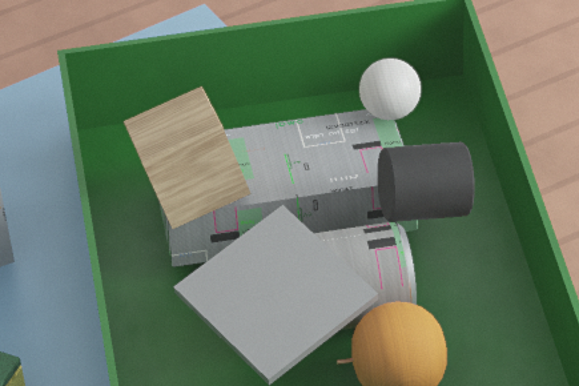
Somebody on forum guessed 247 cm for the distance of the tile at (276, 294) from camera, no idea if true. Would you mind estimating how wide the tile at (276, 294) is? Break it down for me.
Distance from the camera ≈ 146.9 cm
Opposite edges: (221, 336), (331, 250)
Size in pixels = √((331 − 221)² + (336 − 250)²) = 140 px
Focal length ≈ 2290 px
Actual size = distance from the camera × size in pixels ÷ focal length = 146.9 × 140 ÷ 2290 = 9.0 cm
